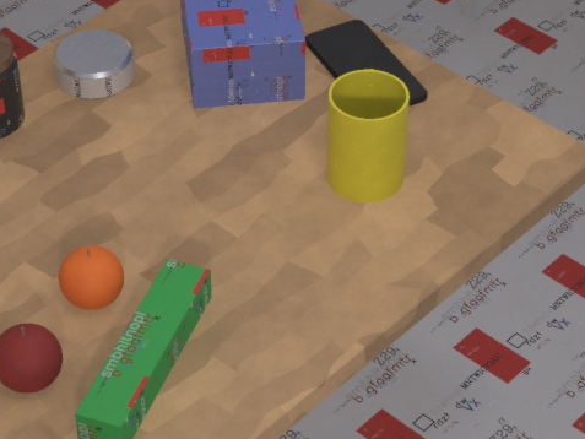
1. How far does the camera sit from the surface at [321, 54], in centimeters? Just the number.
187
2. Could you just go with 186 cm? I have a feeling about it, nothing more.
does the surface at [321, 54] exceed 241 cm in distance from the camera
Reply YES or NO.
NO
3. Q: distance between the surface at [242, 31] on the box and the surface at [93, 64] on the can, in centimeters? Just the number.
16
